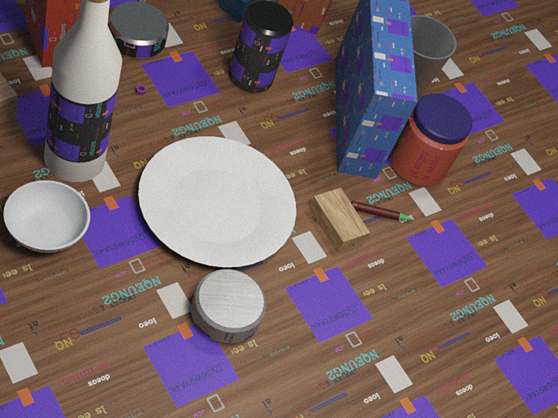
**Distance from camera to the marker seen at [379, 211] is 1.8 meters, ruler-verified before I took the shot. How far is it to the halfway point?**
0.9 meters

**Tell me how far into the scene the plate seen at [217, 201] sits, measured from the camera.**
1.74 meters

